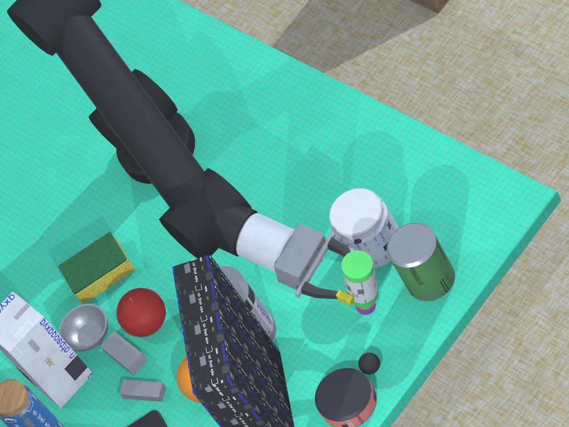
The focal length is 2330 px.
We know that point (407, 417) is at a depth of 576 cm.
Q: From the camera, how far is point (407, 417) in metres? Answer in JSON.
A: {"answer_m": 5.76}
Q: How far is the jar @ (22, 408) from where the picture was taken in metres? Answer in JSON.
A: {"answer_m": 4.52}
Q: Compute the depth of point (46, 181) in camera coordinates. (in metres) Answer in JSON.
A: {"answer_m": 5.04}
